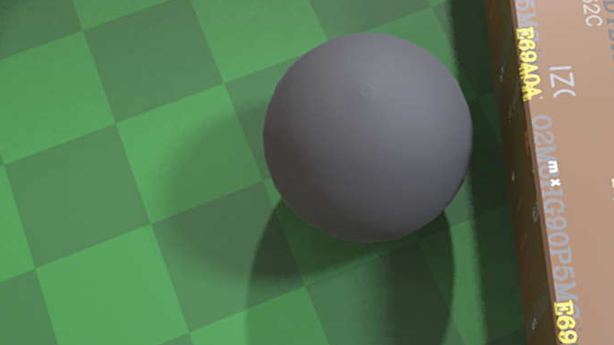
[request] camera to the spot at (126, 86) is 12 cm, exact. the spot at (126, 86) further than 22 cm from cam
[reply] No.
